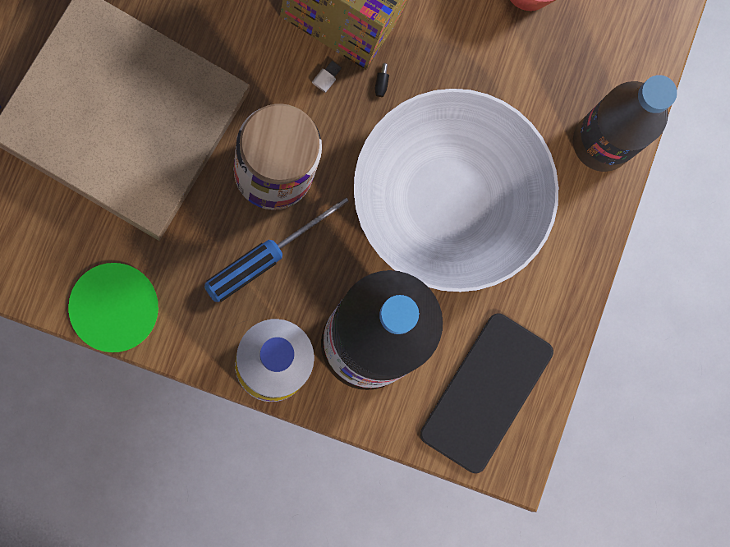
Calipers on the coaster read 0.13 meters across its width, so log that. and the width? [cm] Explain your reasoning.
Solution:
Real size = 13.0 cm (from the question)
Answer: 13.0 cm
